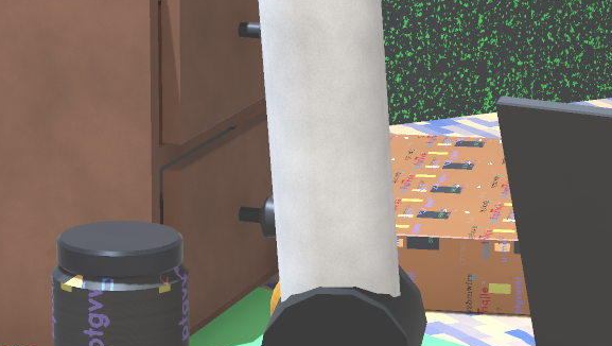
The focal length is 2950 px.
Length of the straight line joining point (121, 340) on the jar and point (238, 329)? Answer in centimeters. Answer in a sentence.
The direct distance between point (121, 340) on the jar and point (238, 329) works out to 35 centimetres.
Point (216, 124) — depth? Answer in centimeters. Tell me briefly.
Measured from the camera, point (216, 124) is 190 centimetres away.
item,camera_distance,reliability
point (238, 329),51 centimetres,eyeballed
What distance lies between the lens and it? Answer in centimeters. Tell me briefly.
The z-distance from the camera to point (238, 329) is 190 centimetres.
